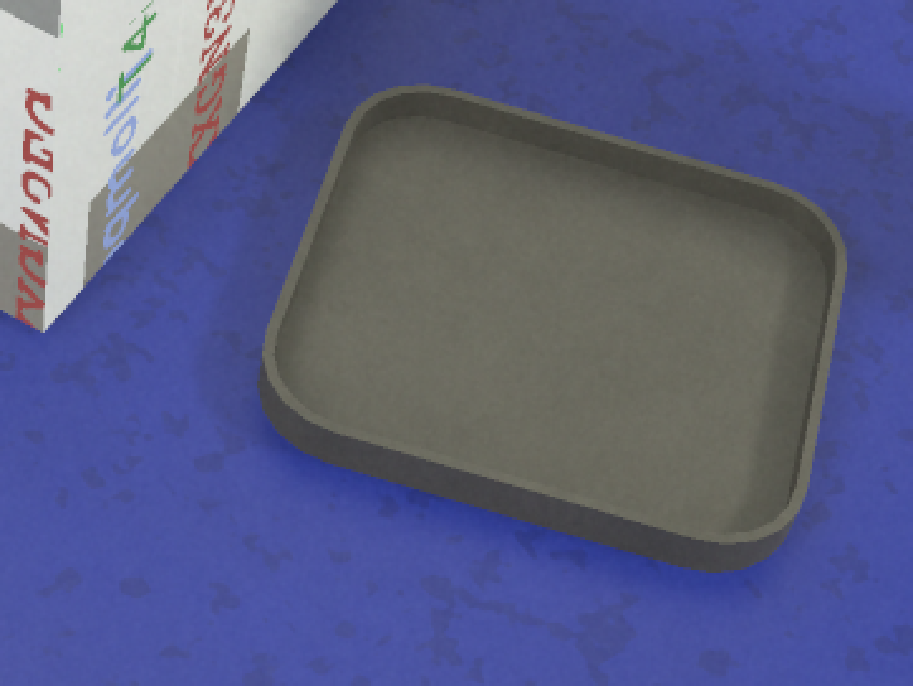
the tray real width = 129 millimeters
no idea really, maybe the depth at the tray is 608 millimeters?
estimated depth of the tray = 589 millimeters
